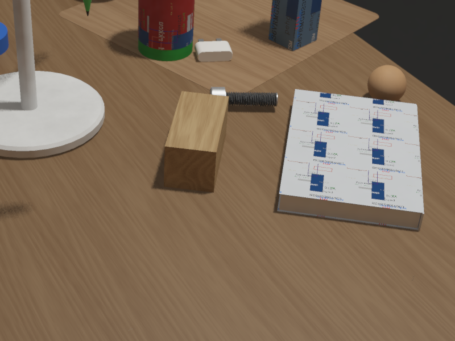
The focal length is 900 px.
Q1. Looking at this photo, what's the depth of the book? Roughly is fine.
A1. 0.87 meters

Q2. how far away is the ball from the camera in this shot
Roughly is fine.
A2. 0.98 meters

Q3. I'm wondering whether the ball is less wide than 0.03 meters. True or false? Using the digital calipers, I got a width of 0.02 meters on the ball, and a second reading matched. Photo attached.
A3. true

